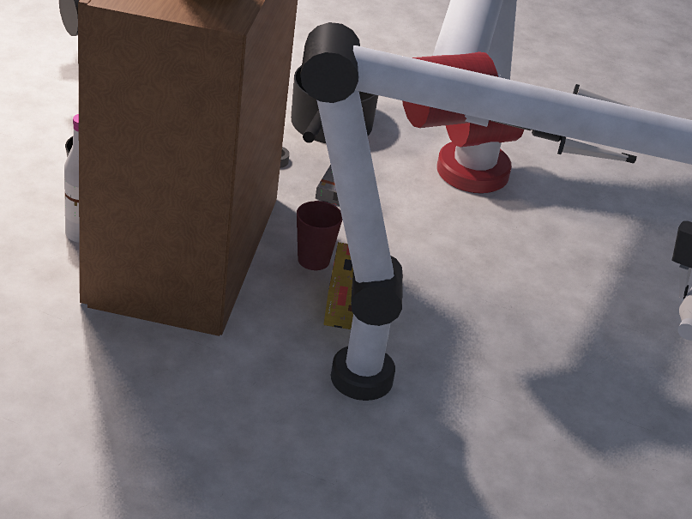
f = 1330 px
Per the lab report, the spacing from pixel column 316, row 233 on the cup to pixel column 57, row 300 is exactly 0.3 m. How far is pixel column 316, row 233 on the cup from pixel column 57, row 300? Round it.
0.3 m
